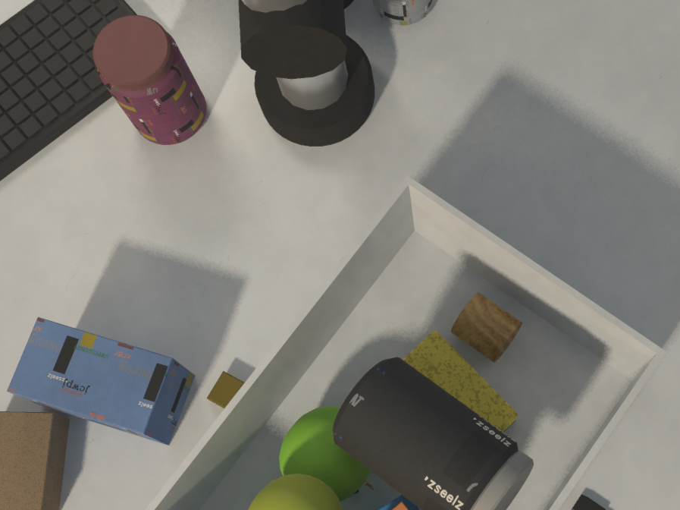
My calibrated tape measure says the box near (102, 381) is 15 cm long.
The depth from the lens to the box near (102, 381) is 90.5 cm.
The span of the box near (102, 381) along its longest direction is 15 cm.
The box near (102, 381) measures 7.4 cm across.
